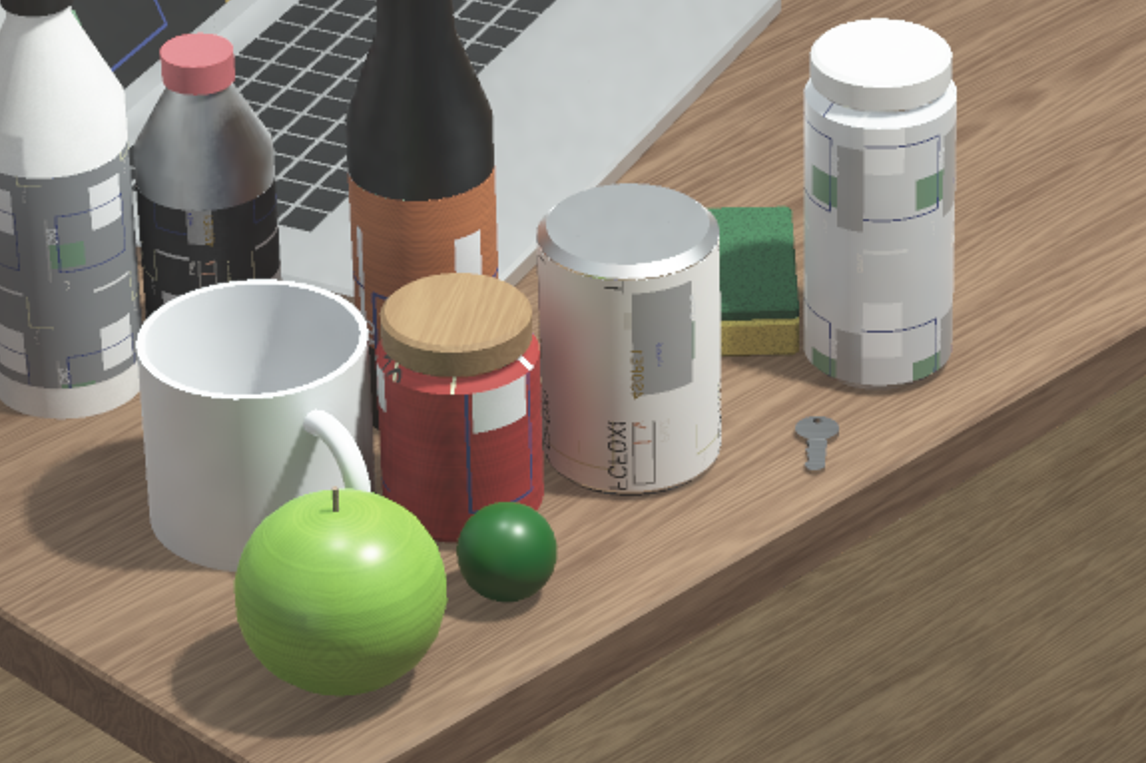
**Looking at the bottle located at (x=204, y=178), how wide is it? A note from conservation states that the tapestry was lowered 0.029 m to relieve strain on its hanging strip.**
0.06 m

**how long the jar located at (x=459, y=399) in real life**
0.1 m

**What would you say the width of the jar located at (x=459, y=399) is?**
0.06 m

